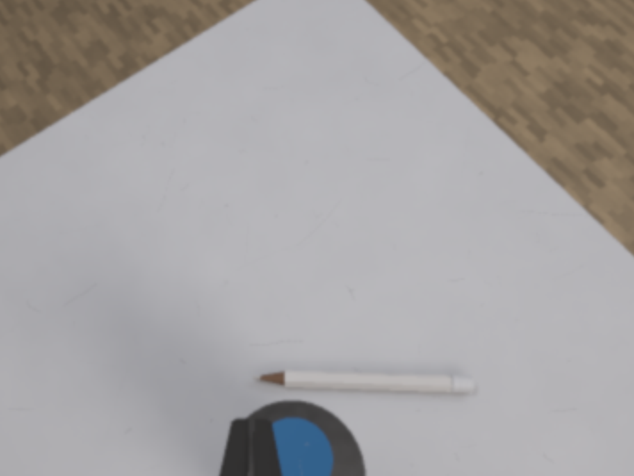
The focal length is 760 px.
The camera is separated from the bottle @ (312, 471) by 30 cm.
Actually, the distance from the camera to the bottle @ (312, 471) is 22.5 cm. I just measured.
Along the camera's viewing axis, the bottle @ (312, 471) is 22.5 cm out.
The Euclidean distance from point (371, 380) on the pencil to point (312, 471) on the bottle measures 15.2 cm.
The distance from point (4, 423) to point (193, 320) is 10.4 cm.
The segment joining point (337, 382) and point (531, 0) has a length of 86.6 cm.
